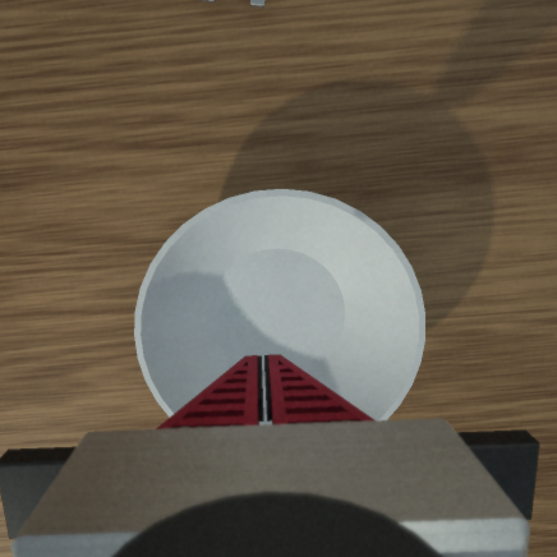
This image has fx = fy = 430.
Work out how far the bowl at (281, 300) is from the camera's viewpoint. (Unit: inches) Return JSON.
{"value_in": 8.9}

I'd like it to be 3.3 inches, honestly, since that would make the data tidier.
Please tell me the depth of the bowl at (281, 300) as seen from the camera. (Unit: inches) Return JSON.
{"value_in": 8.9}

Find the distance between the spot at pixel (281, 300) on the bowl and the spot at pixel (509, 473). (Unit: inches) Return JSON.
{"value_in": 5.6}

